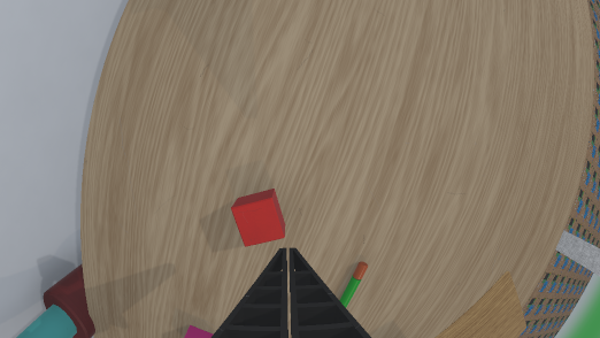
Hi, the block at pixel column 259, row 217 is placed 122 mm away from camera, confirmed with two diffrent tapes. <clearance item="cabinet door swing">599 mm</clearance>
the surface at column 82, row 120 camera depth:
180 mm
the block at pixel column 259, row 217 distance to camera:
122 mm
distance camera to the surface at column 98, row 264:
146 mm
